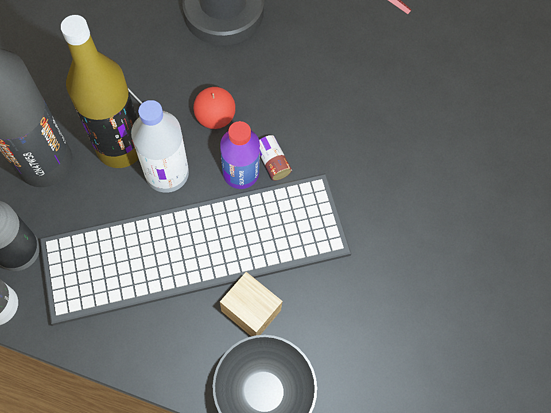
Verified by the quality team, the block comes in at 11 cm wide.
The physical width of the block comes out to 11 cm.
